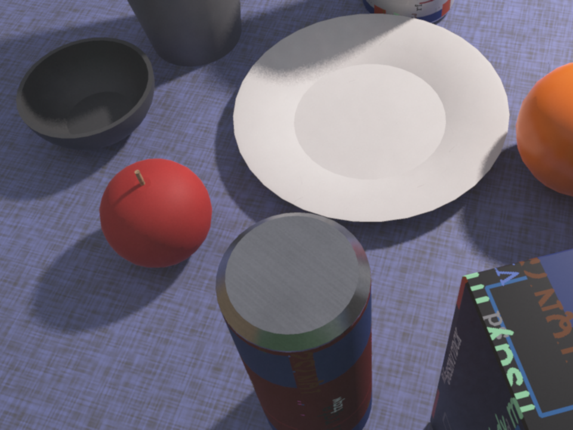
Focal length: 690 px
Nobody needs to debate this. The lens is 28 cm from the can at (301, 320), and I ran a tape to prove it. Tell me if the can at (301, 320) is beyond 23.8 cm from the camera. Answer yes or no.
yes
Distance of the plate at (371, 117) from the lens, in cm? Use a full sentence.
Relative to the camera, the plate at (371, 117) sits at a depth of 54.9 cm.
